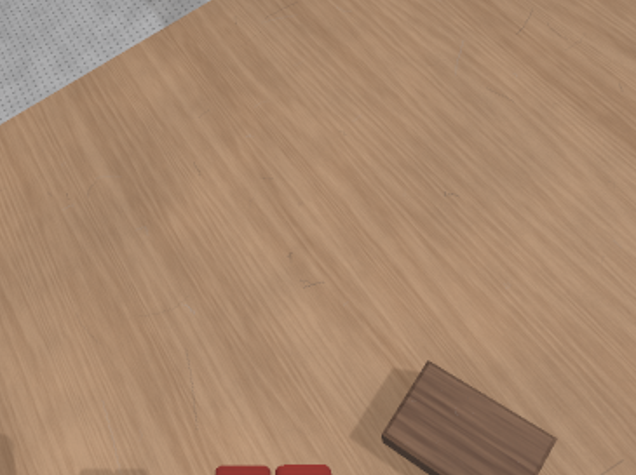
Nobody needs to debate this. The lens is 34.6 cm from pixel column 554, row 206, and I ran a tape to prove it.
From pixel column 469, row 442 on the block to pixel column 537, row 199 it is 13.5 cm.
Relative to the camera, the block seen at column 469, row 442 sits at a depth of 27.7 cm.
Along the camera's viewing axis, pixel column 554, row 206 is 34.6 cm out.
